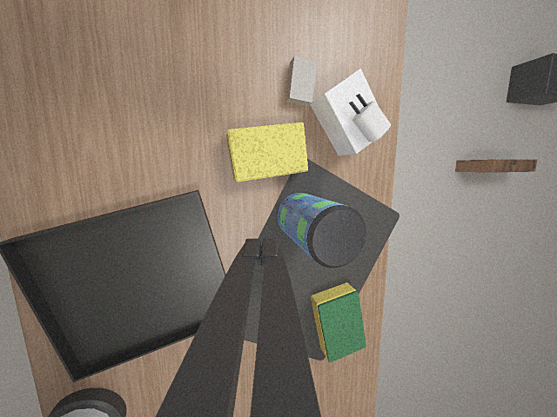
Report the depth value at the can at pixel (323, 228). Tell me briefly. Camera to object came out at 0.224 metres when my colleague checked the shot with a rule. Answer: 0.224 metres, going by the figure you gave.
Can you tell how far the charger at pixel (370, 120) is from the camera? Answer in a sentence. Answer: The camera is 0.275 metres from the charger at pixel (370, 120).
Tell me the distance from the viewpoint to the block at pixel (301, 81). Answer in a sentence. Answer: The depth is 0.296 metres.
